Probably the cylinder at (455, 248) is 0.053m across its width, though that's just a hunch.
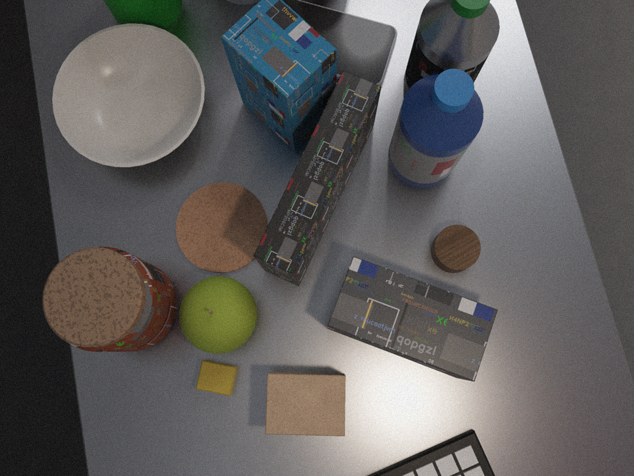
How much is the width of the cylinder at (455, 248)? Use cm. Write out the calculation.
Distance from the camera ≈ 57.2 cm
Opposite edges: (438, 266), (473, 231)
Size in the image = √((473 - 438)² + (266 - 231)²) = 49 px
Focal length ≈ 610 px
Actual size = distance from the camera × size in the image / focal length = 57.2 × 49 / 610 = 4.6 cm
